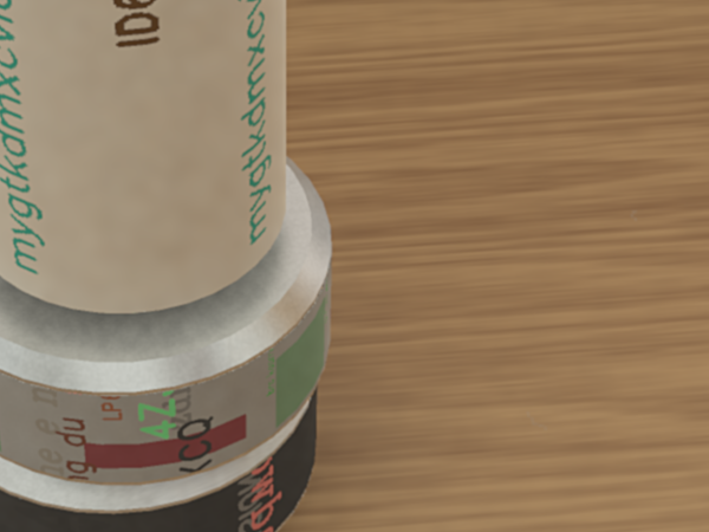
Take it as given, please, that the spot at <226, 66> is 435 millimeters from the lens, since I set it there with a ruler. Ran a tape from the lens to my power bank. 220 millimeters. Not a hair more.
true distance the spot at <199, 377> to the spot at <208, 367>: 3 millimeters
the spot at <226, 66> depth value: 435 millimeters
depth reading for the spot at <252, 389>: 478 millimeters
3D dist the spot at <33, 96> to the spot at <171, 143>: 26 millimeters
